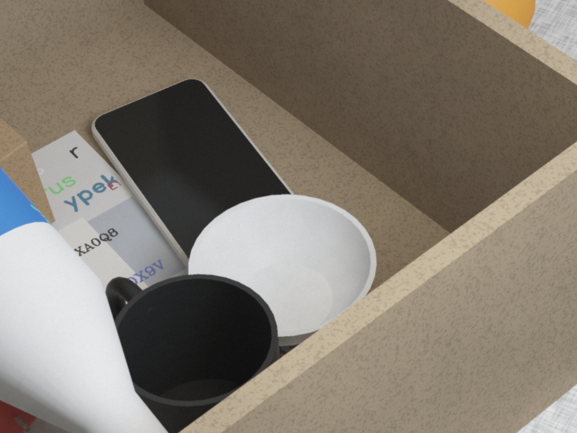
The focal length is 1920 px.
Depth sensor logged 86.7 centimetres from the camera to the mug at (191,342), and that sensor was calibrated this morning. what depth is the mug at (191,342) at 86.7 centimetres
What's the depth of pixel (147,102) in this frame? 101 centimetres
